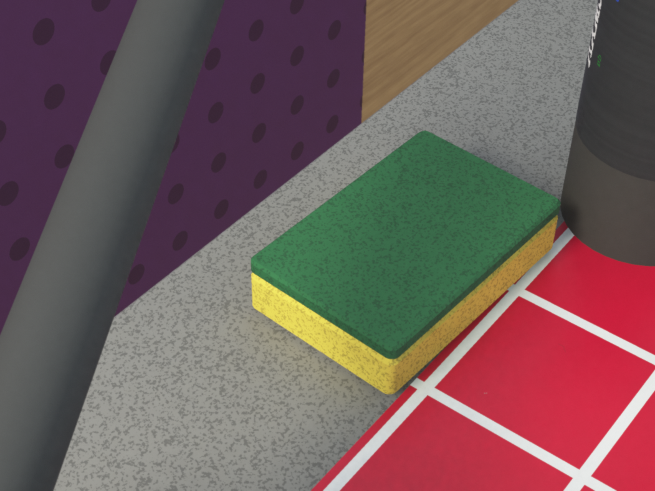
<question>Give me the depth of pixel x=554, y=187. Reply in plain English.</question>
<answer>The depth at pixel x=554, y=187 is 0.49 m.</answer>
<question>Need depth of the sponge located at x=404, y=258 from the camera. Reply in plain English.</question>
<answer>The distance between the lens and the sponge located at x=404, y=258 is 0.42 m.</answer>
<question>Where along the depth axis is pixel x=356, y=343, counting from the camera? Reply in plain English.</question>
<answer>The range from the camera to pixel x=356, y=343 is 0.4 m.</answer>
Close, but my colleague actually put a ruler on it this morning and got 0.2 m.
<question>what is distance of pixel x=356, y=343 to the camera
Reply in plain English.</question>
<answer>Along the camera's viewing axis, pixel x=356, y=343 is 0.2 m out.</answer>
